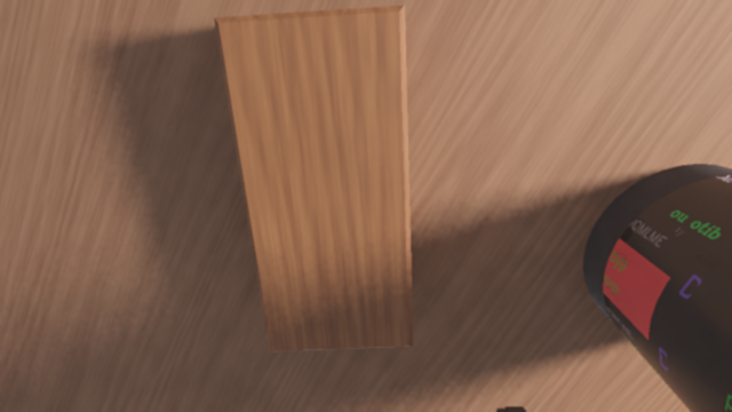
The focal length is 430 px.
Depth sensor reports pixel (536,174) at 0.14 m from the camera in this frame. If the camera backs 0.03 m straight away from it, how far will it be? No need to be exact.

Going by the figure you gave, it's 0.17 m.

